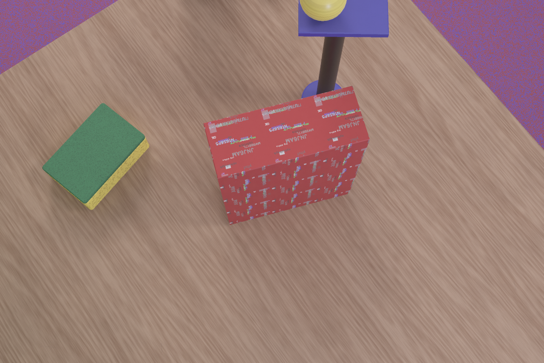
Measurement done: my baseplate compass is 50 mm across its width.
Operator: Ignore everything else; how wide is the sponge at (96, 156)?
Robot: 79 mm
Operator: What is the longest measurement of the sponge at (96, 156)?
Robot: 111 mm
